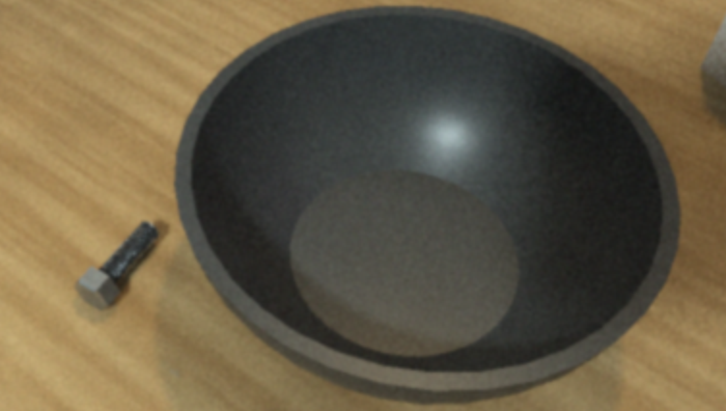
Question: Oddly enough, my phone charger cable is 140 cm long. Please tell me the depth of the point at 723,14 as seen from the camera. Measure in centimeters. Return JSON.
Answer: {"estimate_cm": 25.7}

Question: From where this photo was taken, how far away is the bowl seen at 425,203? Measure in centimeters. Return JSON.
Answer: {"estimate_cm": 20.3}

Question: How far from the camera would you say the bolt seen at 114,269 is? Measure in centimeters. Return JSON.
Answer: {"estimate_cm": 18.3}

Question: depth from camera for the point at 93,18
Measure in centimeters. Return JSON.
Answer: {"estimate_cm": 23.8}

